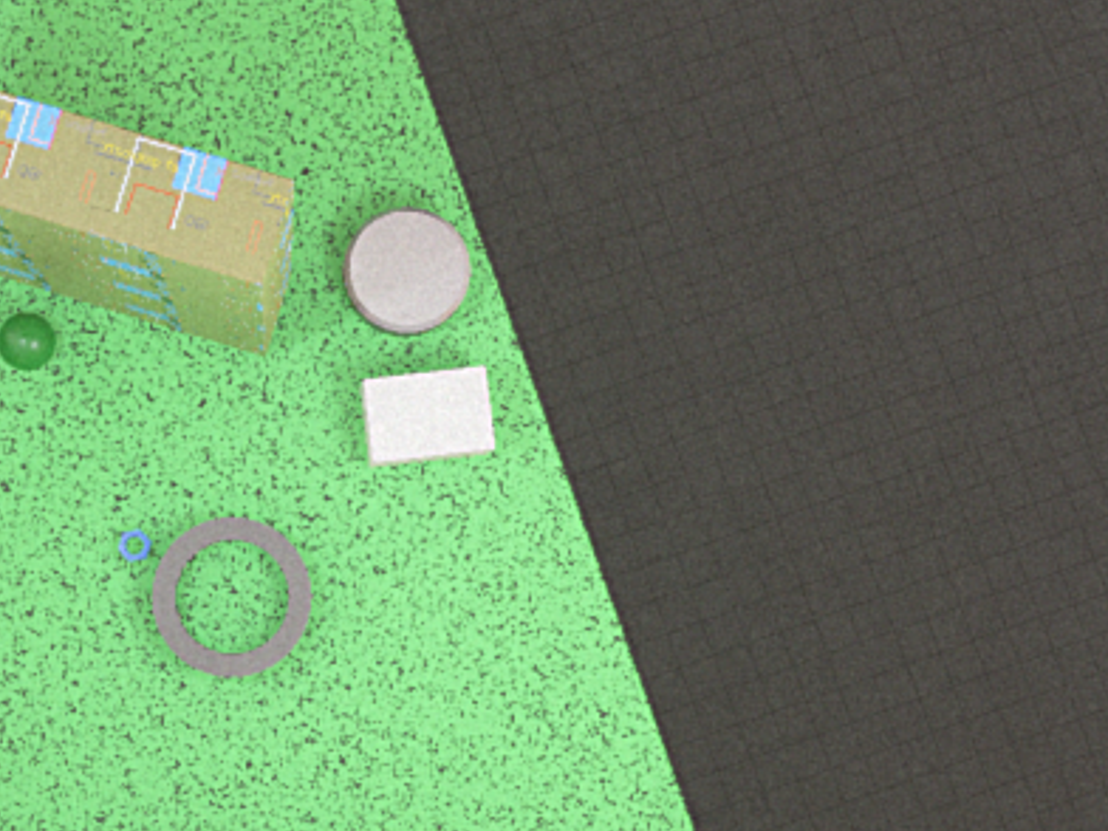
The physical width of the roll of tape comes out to 0.103 m.
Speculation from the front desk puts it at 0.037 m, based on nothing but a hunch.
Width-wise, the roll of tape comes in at 0.103 m.
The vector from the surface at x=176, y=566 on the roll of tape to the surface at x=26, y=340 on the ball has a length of 0.18 m.
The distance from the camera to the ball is 1.34 m.
